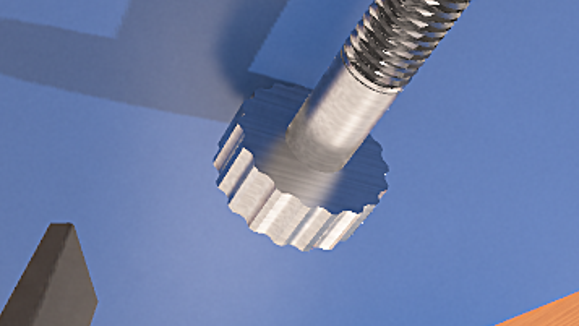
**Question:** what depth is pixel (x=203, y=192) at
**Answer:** 274 mm

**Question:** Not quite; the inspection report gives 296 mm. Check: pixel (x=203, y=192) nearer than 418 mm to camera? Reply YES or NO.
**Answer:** YES

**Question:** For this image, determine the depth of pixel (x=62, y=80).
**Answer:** 250 mm

